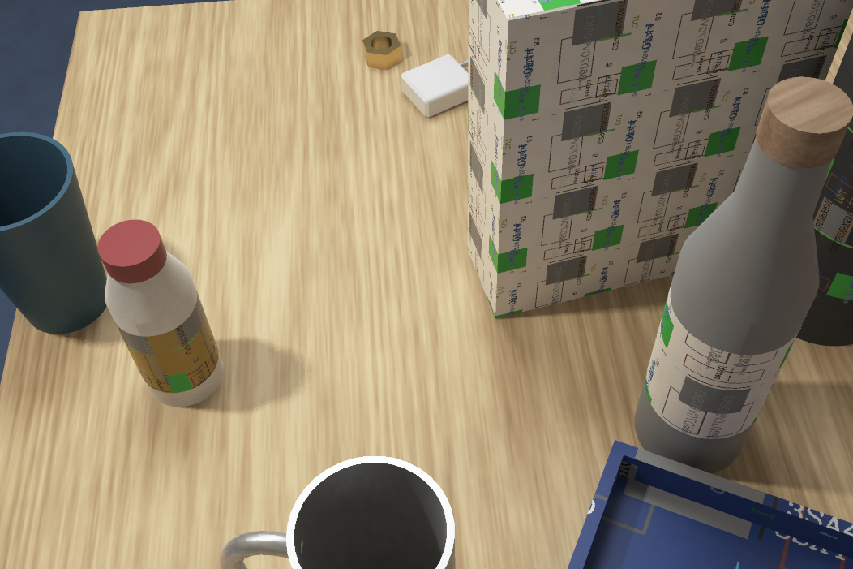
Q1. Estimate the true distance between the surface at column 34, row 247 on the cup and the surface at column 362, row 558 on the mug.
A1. 9.3 inches

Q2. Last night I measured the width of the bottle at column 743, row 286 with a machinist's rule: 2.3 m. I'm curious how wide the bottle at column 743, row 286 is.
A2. That 2.3 m doesn't fit this picture. I'd estimate 2.3 inches.

